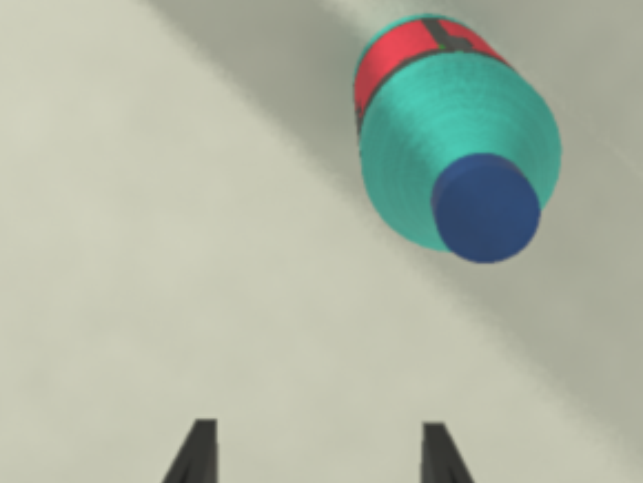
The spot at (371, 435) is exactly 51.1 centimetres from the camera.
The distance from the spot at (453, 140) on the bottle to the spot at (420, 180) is 1.7 centimetres.
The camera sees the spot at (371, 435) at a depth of 51.1 centimetres.
